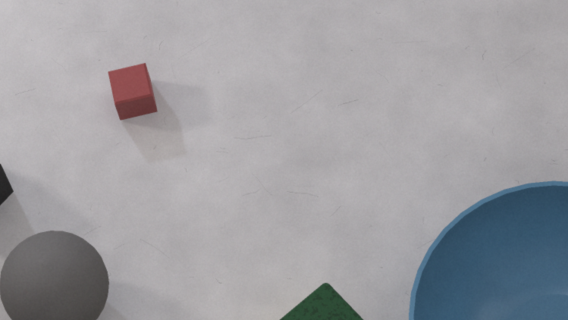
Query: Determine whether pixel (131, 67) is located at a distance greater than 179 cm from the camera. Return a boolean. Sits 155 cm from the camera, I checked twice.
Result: False
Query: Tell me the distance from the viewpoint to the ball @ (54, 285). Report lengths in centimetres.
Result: 145 cm
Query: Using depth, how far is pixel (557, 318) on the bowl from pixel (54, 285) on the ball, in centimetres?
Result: 31 cm
